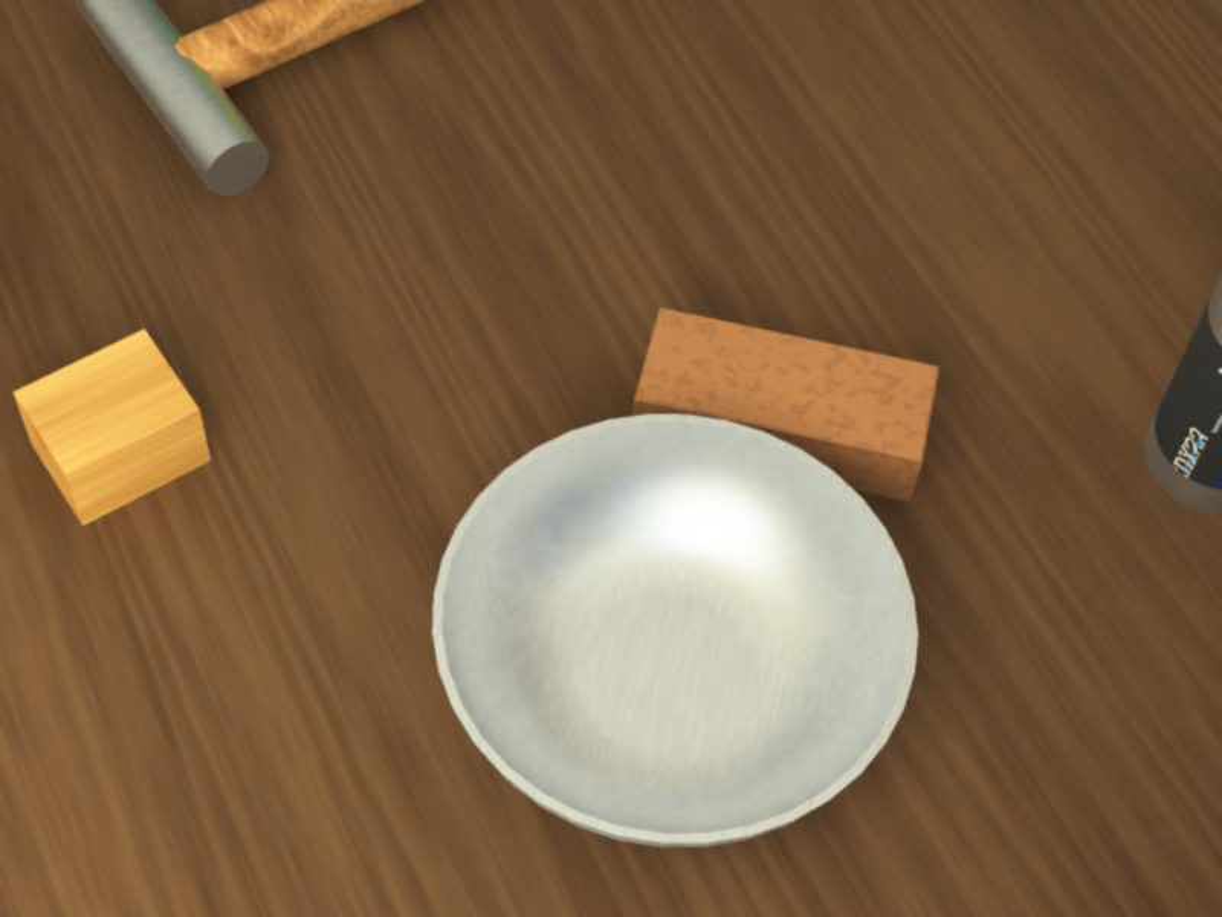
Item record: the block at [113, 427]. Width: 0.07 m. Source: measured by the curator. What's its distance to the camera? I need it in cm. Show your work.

Real span = 7.0 cm (given)
Endpoints: (43, 460), (186, 389)
Span in pixels = √((186 − 43)² + (460 − 389)²) = 160 px
Focal length ≈ 2080 px
Depth = focal length × real span ÷ span in pixels = 2080 × 7.0 ÷ 160 = 91.0 cm
